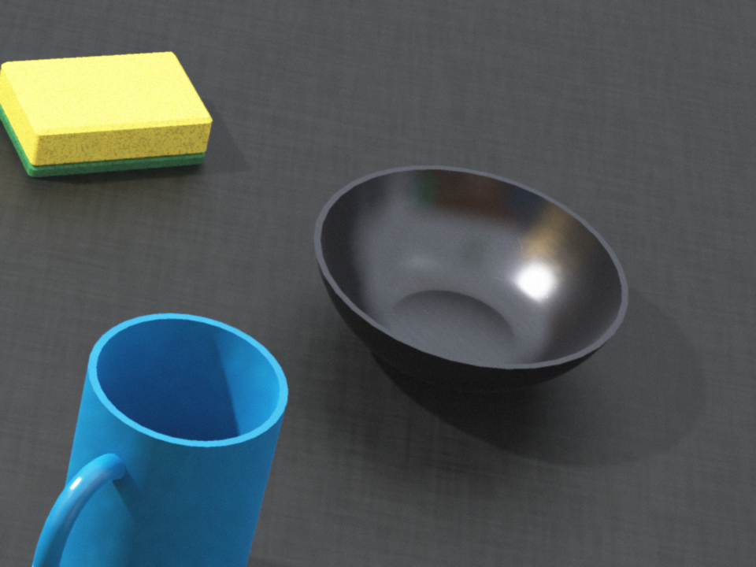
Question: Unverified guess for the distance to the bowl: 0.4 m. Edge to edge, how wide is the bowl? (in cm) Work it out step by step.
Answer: Distance ≈ 129.4 cm
Edges: (315, 230), (616, 330)
Size in the image = √((616 − 315)² + (330 − 230)²) = 317 px
Focal length ≈ 2930 px
Real size = distance × size in the image / focal length = 129.4 × 317 / 2930 = 14.0 cm
